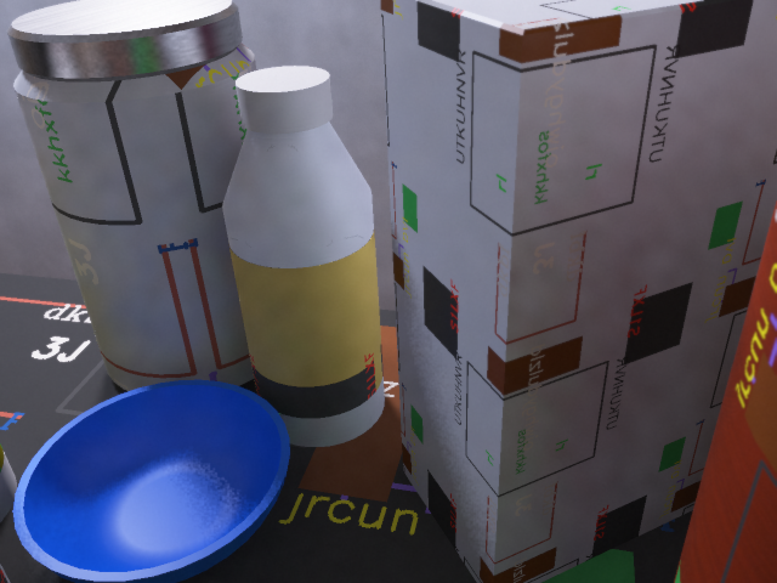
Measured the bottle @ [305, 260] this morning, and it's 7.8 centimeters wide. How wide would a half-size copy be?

It works out to 3.9 centimeters.

